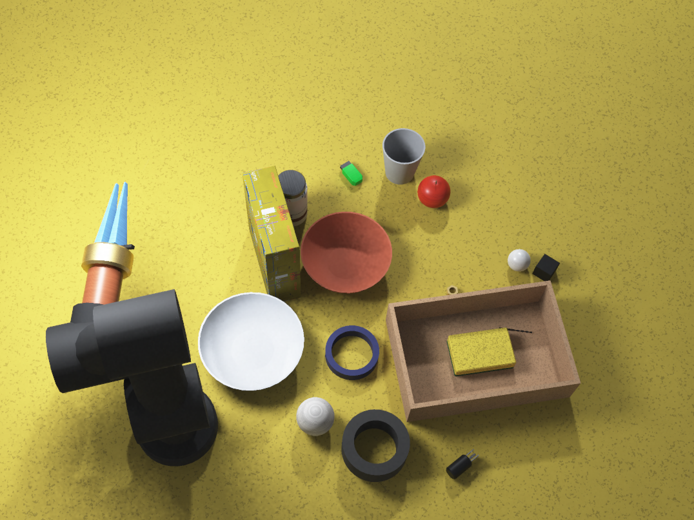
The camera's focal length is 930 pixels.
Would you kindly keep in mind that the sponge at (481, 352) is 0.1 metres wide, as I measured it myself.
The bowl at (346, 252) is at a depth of 2.33 metres.
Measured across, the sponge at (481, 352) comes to 0.1 metres.
